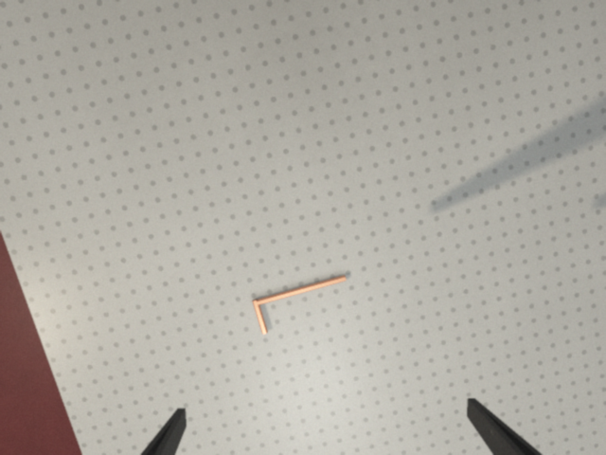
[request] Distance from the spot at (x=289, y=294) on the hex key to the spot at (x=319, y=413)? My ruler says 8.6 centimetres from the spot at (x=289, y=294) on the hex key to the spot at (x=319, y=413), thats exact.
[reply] 8.6 centimetres.
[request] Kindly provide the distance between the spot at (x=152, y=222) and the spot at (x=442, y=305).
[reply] 18.9 centimetres.
